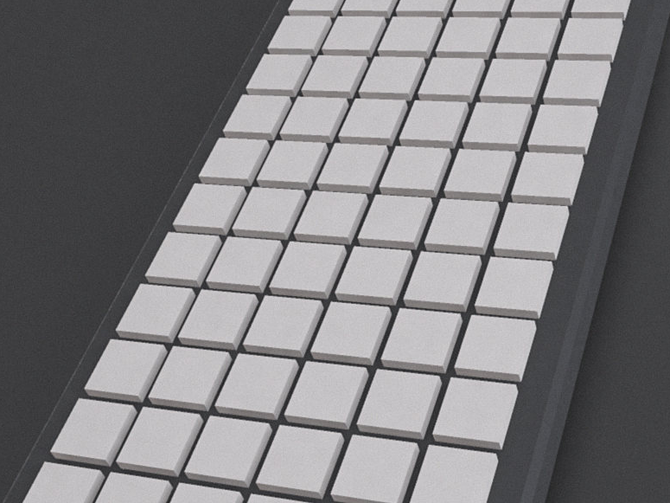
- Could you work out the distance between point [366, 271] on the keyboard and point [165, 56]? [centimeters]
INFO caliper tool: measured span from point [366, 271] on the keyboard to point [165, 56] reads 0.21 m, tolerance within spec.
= 21
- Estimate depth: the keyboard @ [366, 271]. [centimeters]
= 45.6
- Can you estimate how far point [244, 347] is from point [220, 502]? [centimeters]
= 6.5
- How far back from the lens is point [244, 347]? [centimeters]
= 45.3
